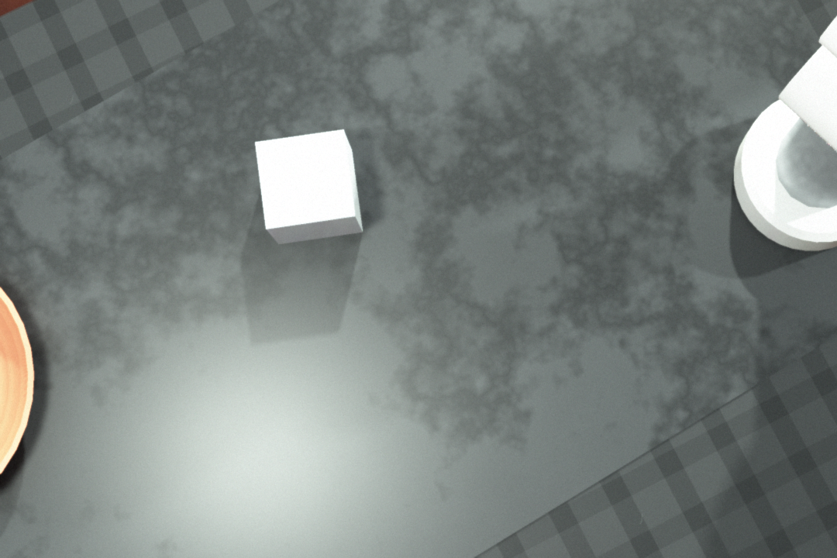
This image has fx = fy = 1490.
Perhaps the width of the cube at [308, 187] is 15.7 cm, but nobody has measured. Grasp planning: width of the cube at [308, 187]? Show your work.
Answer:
Depth ≈ 77.0 cm
Edges: (262, 194), (355, 180)
Size in pixels = √((355 - 262)² + (194 - 180)²) = 94 px
Real size = depth × size in pixels / focal length = 77.0 × 94 / 1490 = 4.9 cm
